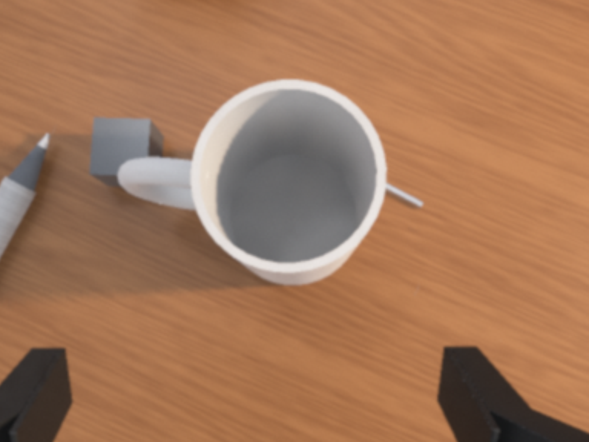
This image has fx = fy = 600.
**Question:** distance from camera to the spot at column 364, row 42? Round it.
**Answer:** Around 30 cm.

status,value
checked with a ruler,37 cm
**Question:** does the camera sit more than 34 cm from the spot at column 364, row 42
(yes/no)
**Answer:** Yes.

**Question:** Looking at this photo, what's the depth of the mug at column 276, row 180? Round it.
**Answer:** Around 35 cm.

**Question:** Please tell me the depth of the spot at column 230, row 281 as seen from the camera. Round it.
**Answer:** Around 35 cm.

